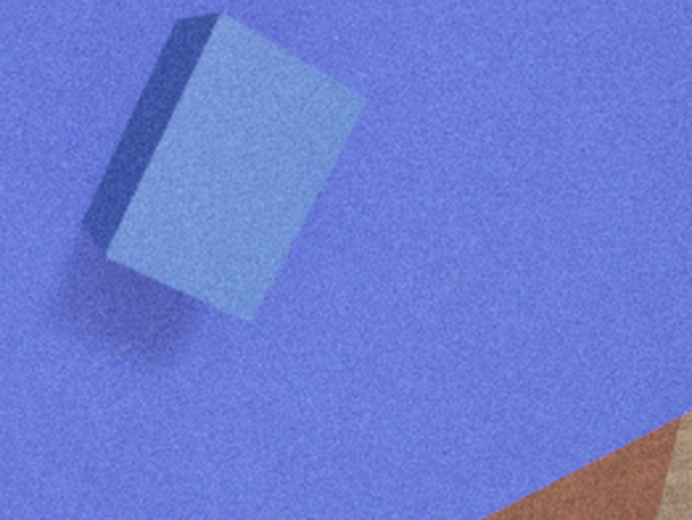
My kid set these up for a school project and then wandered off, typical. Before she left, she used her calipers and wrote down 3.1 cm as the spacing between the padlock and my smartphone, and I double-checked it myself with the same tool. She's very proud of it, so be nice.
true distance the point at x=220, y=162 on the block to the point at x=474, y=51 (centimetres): 8.2
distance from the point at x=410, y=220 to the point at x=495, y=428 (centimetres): 6.7
